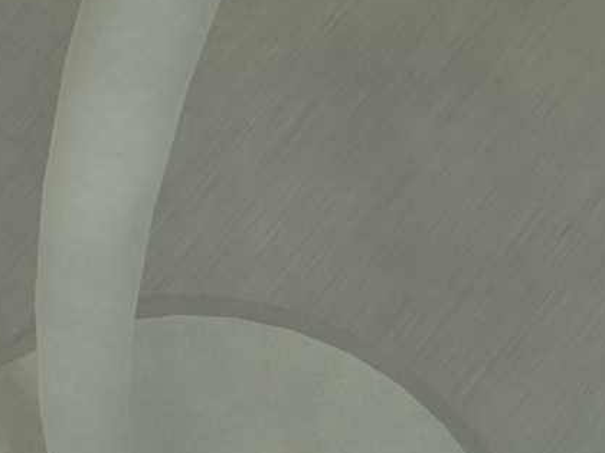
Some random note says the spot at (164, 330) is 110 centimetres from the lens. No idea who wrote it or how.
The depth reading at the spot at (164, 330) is 56.3 centimetres.
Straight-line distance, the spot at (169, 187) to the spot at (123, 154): 35.6 centimetres.
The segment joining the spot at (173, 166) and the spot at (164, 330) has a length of 4.9 centimetres.
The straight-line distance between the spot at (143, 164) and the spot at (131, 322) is 5.1 centimetres.
